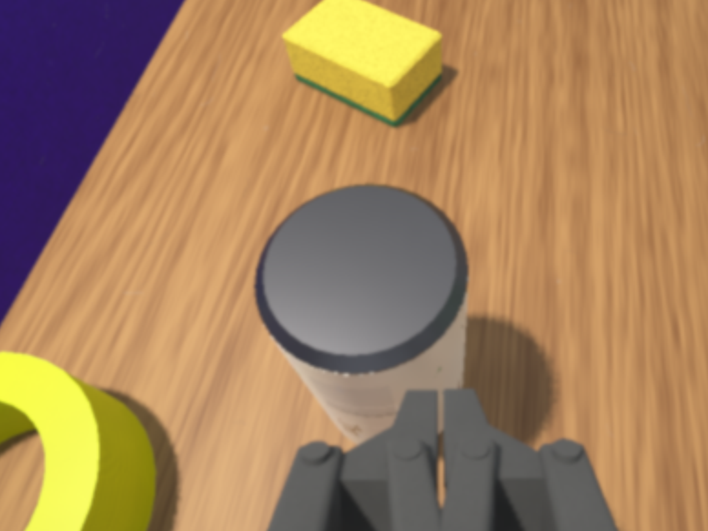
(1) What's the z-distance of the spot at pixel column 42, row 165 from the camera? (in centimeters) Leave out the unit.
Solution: 74.7
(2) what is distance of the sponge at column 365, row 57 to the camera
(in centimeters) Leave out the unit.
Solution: 33.7
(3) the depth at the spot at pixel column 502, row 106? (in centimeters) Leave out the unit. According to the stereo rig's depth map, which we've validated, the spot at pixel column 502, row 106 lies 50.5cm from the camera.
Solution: 50.5
